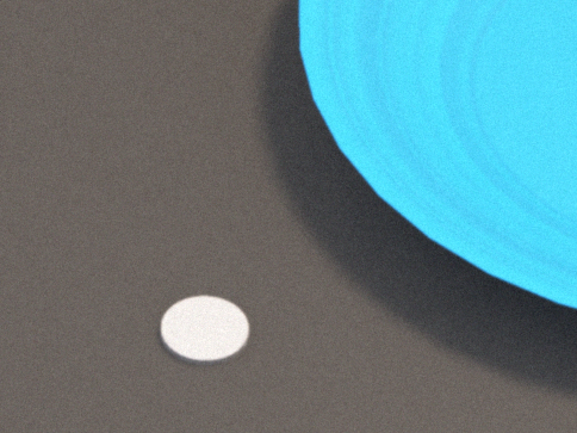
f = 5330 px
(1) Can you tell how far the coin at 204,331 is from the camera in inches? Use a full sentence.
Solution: The range from the camera to the coin at 204,331 is 44.9 inches.
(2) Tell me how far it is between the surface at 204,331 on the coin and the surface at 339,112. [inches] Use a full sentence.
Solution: The distance from the surface at 204,331 on the coin to the surface at 339,112 is 2.3 inches.
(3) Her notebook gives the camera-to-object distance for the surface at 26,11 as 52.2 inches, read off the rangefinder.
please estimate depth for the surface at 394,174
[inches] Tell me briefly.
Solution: The surface at 394,174 sits 49.5 inches from the camera.
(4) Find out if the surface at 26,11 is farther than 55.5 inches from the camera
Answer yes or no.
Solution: No.
